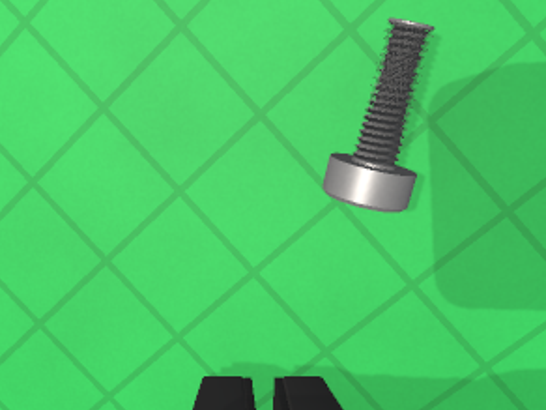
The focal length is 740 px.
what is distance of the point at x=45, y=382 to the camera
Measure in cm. The camera is separated from the point at x=45, y=382 by 15.4cm.
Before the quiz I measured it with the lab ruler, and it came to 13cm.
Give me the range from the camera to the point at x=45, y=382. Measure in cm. The point at x=45, y=382 is at a depth of 13cm.
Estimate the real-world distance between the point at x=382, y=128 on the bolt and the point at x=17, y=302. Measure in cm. As the crow flies, the point at x=382, y=128 on the bolt to the point at x=17, y=302 is 7cm.
